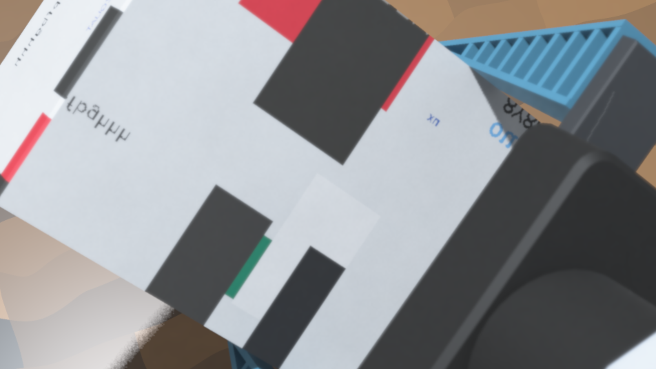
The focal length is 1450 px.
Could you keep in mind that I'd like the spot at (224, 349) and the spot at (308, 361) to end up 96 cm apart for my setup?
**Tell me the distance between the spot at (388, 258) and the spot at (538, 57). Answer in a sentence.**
It's about 6.6 cm.

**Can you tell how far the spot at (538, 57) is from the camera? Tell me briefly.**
About 33.2 cm.

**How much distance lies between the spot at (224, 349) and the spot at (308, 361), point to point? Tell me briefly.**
About 14.5 cm.

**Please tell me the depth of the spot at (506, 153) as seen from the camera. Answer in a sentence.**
Its depth is about 37 cm.

